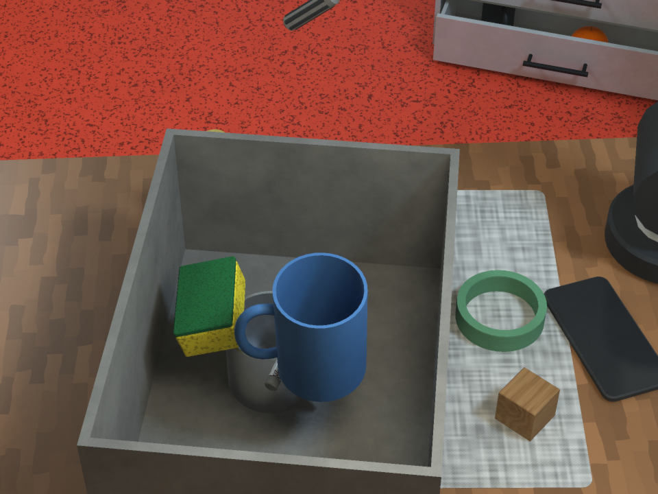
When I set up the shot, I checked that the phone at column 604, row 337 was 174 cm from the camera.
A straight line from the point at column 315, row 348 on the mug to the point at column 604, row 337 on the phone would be 46 cm long.
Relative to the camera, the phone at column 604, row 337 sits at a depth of 174 cm.
